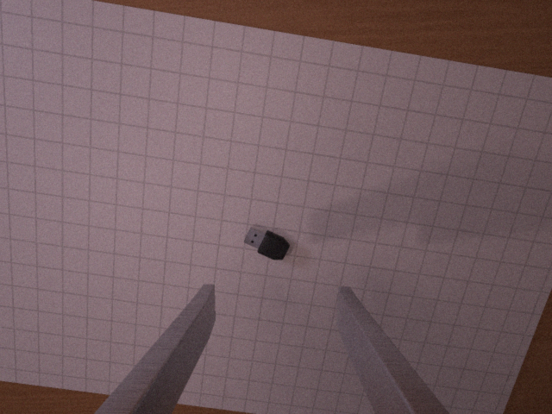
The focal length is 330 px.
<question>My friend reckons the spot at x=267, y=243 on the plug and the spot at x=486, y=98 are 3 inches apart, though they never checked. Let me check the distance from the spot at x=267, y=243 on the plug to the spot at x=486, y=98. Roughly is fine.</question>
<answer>7 inches</answer>
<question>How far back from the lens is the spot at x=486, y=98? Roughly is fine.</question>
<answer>9 inches</answer>
